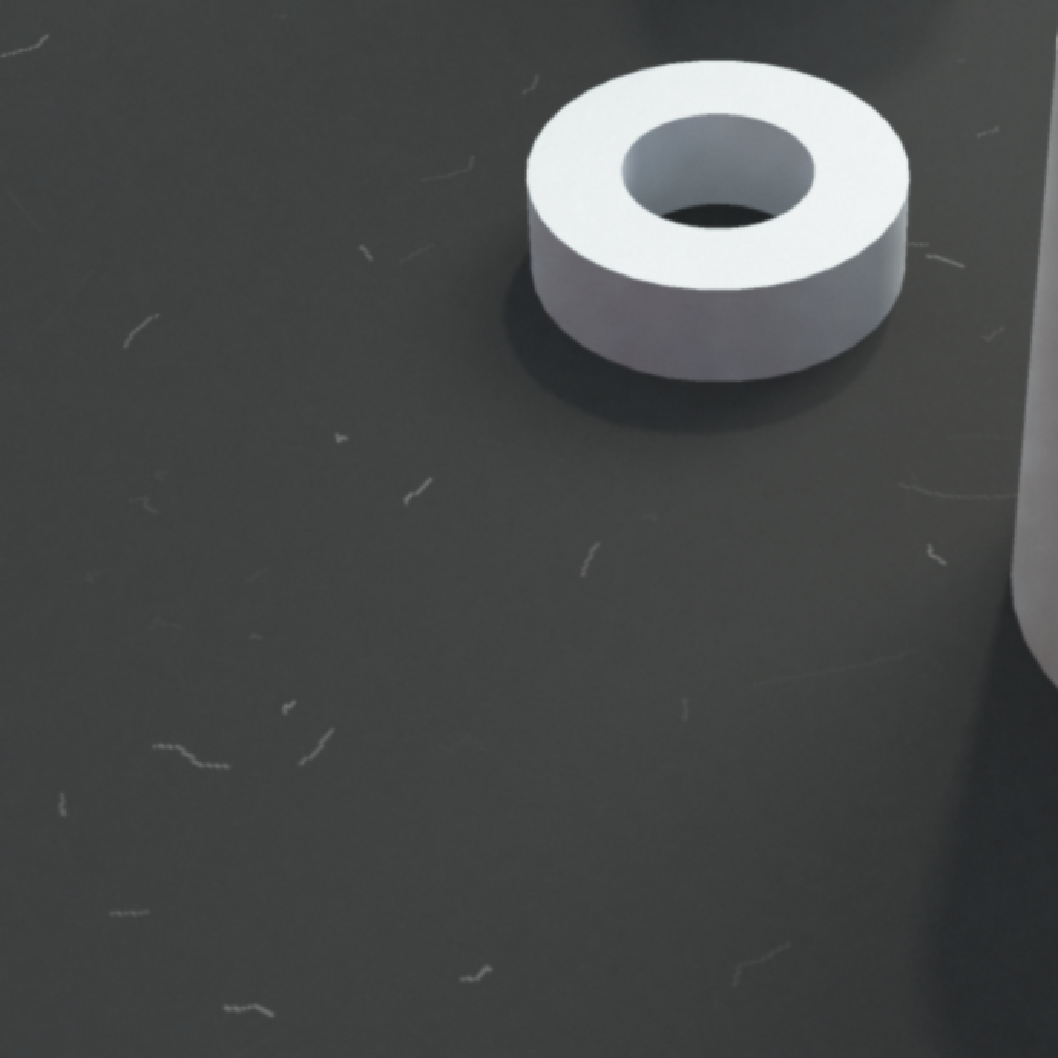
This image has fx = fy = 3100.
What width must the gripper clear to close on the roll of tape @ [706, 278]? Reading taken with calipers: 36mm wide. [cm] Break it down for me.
Physical size = 3.6 cm (as stated)
Answer: 3.6 cm
